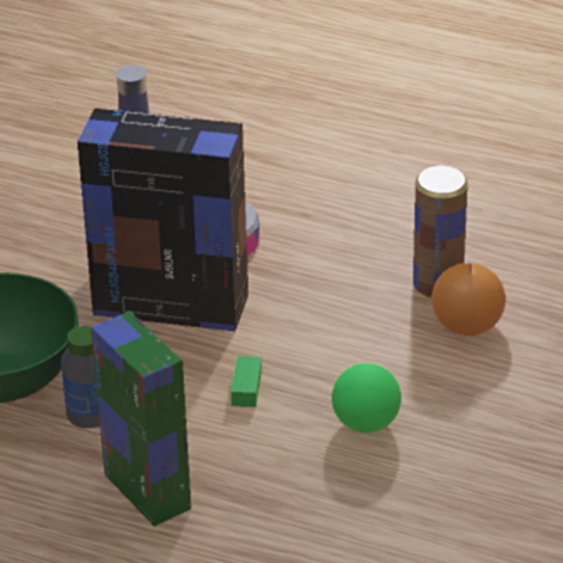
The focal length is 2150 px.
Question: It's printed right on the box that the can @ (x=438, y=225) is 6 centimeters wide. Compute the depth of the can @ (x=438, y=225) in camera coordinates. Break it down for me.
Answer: Real size ~ 6.0 cm (given)
Edge pixels: (415, 232), (465, 233)
Size in pixels = sqrt((465 - 415)**2 + (233 - 232)**2) = 50 px
Depth = focal length * real size / size in pixels = 2150 * 6.0 / 50 = 258.0 cm
